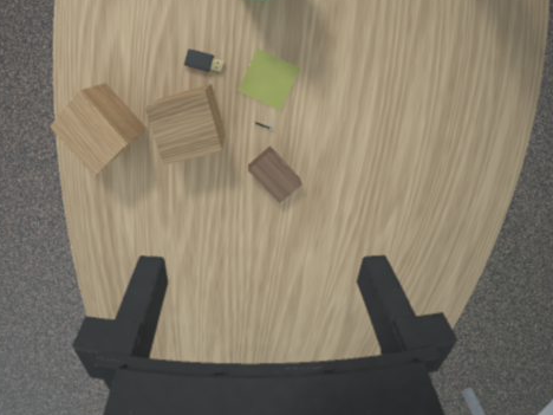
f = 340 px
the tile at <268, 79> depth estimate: 34.1 centimetres.
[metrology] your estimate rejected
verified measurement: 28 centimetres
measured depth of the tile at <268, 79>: 28 centimetres.
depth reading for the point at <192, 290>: 37.8 centimetres.
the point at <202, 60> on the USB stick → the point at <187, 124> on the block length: 6.3 centimetres.
